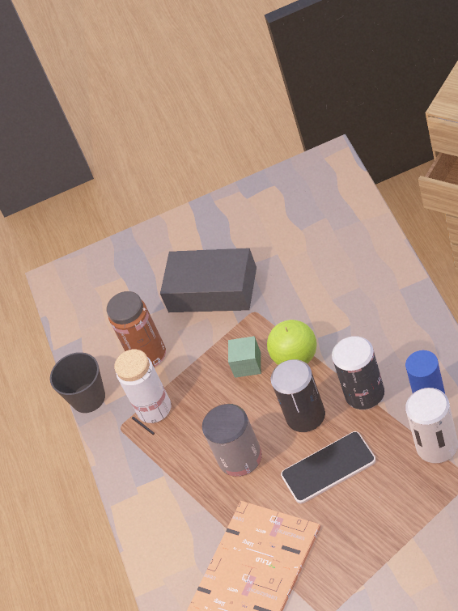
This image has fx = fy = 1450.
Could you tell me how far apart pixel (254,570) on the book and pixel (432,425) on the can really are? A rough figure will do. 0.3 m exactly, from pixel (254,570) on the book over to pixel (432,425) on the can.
0.3 m
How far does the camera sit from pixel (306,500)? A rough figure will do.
approx. 1.9 m
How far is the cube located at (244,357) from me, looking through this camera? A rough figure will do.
approx. 2.1 m
